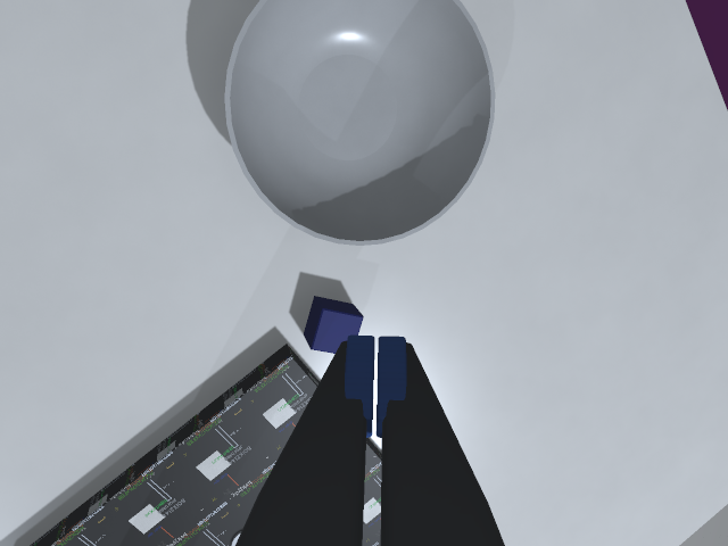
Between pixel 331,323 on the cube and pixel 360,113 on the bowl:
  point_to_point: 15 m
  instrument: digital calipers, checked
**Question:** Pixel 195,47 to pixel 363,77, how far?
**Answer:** about 10.9 cm

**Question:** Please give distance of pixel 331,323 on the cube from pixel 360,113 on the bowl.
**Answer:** Roughly 14.6 cm. The 15 m figure must have the wrong number or unit.

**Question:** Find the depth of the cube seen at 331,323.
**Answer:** about 40.4 cm

